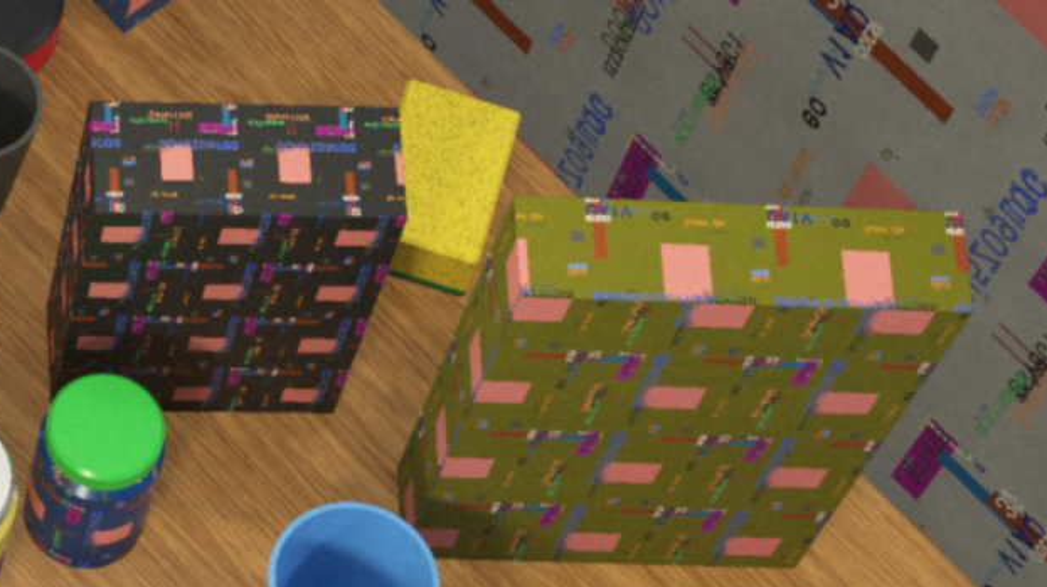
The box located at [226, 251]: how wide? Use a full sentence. The width of the box located at [226, 251] is 0.16 metres.
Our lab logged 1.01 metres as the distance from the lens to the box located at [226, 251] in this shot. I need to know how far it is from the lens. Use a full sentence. The distance between the lens and the box located at [226, 251] is 1.01 metres.
